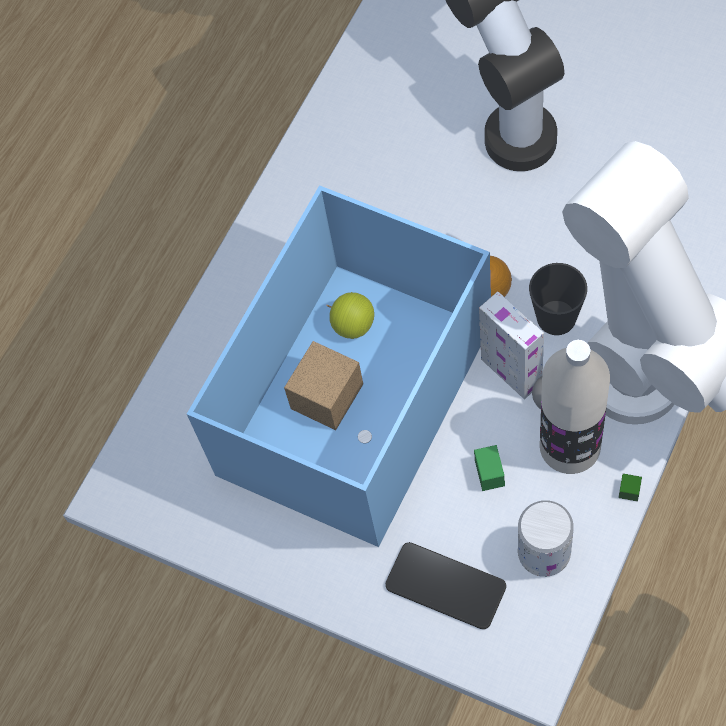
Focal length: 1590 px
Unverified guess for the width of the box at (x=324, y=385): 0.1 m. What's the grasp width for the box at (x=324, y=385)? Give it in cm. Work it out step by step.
Distance ≈ 225.9 cm
Endpoints: (296, 368), (352, 401)
Size in pixels = √((352 − 296)² + (401 − 368)²) = 65 px
Physical size = distance × size in pixels ÷ focal length = 225.9 × 65 ÷ 1590 = 9.2 cm
